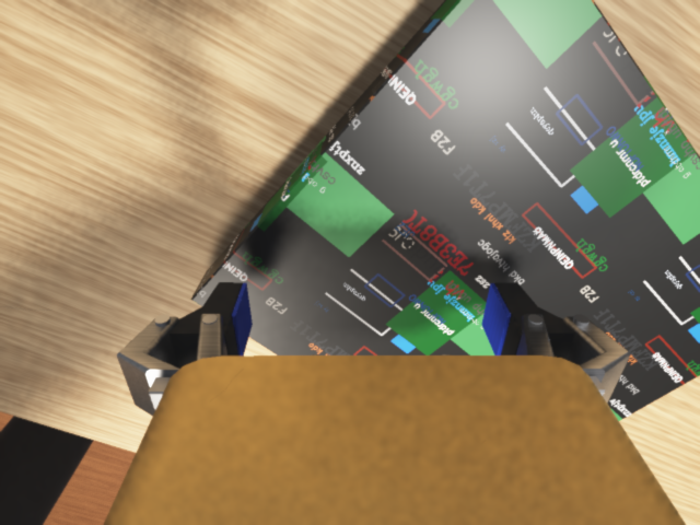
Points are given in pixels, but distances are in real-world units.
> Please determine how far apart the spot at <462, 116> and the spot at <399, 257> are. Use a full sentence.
A string stretched from the spot at <462, 116> to the spot at <399, 257> would measure 6 cm.
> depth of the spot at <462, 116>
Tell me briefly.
The spot at <462, 116> is at a depth of 15 cm.
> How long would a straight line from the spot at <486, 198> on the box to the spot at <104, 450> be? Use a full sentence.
The Euclidean distance from the spot at <486, 198> on the box to the spot at <104, 450> measures 157 cm.
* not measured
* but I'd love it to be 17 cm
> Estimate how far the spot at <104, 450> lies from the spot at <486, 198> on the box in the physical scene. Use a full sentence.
The 3D distance between the spot at <486, 198> on the box and the spot at <104, 450> comes to 157 cm.
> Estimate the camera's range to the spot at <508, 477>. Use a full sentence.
Relative to the camera, the spot at <508, 477> sits at a depth of 8 cm.
